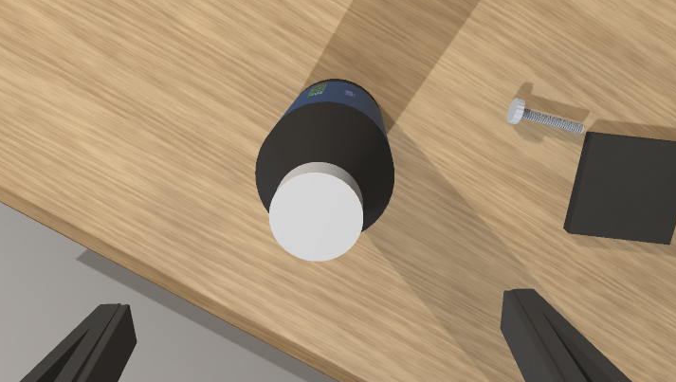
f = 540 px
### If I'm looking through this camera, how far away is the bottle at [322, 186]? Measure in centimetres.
16.9

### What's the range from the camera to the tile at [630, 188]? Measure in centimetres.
31.4

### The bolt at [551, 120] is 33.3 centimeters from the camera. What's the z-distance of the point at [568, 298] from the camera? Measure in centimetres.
38.1

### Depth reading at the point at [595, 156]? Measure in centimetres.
34

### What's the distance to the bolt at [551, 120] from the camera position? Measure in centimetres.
33.3

